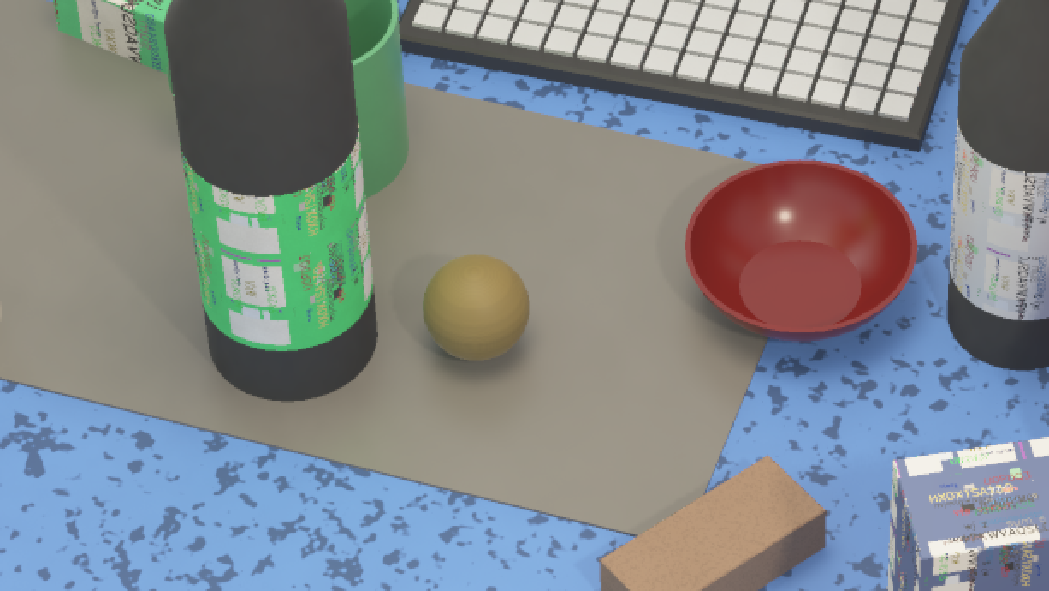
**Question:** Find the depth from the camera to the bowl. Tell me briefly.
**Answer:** Close to 2.27 metres.

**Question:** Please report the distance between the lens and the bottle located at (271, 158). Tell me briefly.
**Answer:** Roughly 2.07 metres.

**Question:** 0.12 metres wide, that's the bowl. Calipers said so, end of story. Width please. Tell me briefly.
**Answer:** It's 0.12 metres.

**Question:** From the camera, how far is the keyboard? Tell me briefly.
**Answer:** It's 2.36 metres away.

